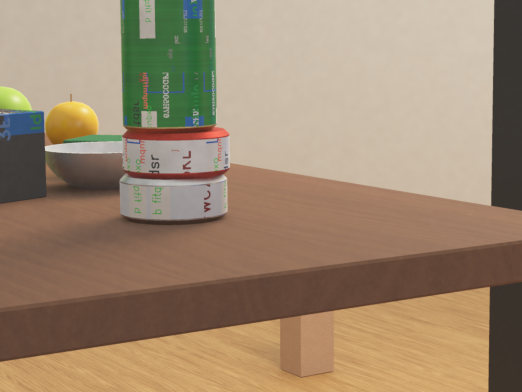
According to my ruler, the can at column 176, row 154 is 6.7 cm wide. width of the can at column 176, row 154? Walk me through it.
Real size ≈ 6.7 cm (from the question)
No estimate is needed, so the answer is 6.7 cm.
